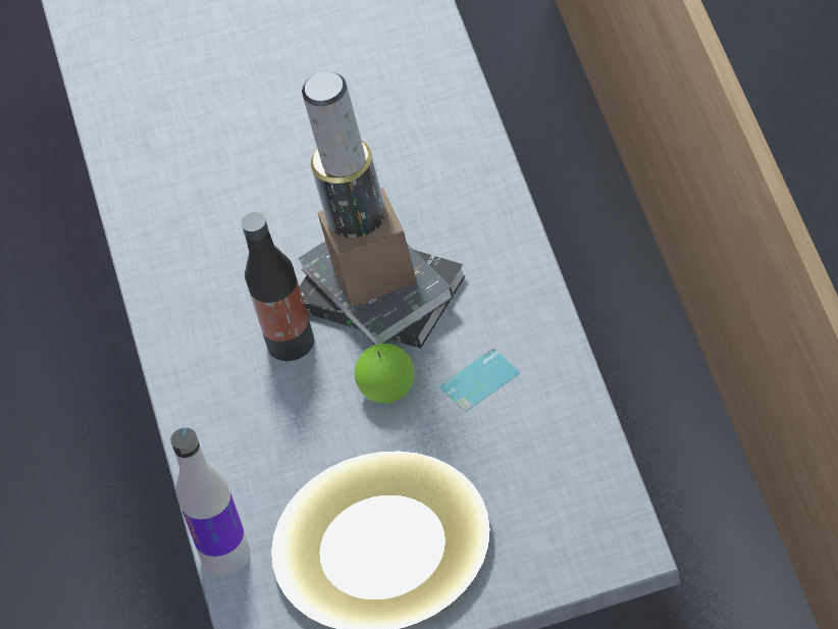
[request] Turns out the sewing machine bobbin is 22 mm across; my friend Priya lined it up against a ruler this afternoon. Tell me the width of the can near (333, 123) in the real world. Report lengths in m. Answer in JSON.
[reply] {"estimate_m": 0.05}
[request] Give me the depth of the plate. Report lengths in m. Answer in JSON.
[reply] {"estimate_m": 3.94}
